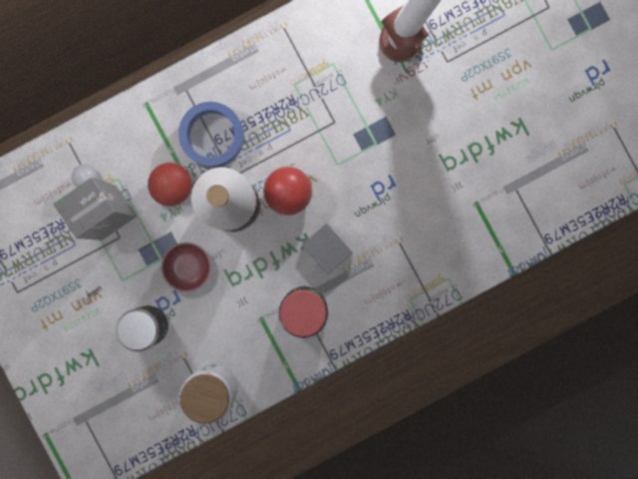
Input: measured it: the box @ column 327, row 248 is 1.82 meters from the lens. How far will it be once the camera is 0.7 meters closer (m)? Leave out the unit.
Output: 1.12
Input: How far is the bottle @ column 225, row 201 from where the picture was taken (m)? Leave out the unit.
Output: 1.53
